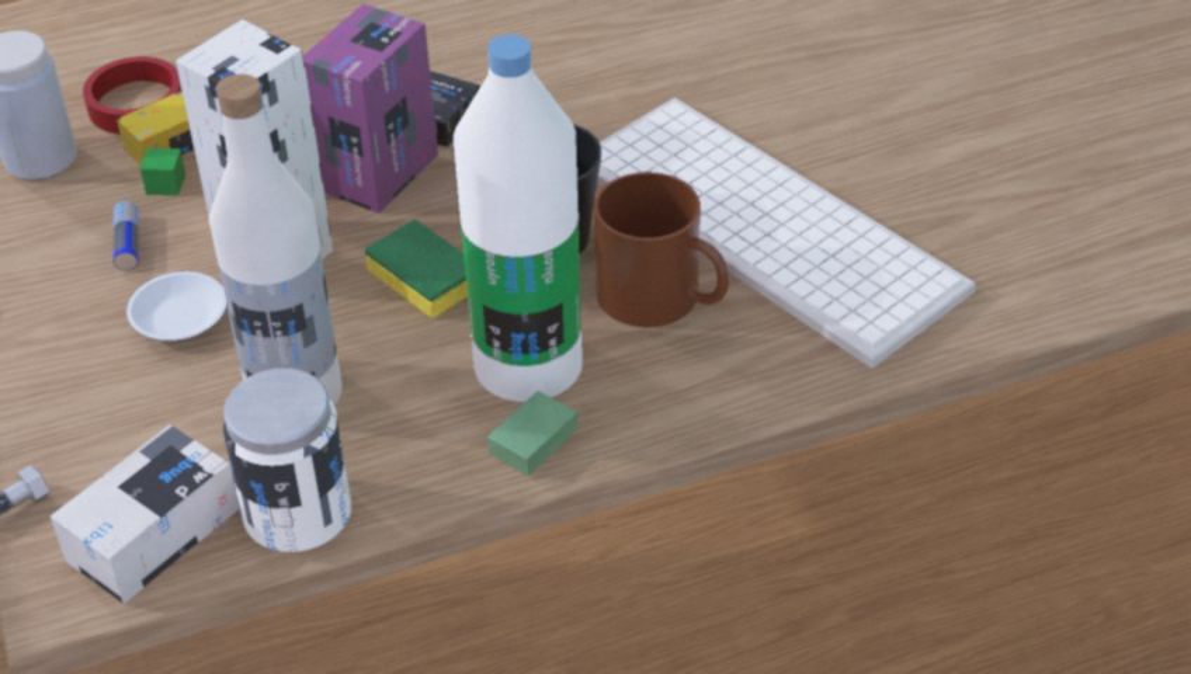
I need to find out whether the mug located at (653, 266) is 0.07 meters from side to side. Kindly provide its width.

0.09 meters

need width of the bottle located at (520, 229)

0.09 meters

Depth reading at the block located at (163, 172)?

1.65 meters

